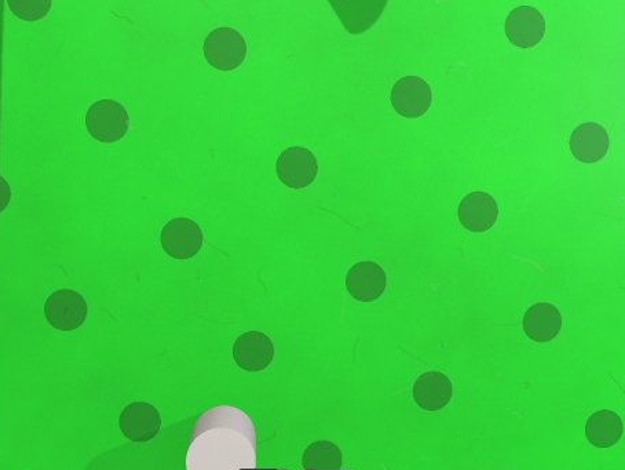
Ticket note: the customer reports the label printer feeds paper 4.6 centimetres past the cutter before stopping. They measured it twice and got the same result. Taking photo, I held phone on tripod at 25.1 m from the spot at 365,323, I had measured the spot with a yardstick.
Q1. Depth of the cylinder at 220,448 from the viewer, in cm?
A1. about 22.5 centimetres

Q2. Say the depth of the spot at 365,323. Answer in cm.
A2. 25.1 m can't be right. It looks like about 25.1 centimetres.

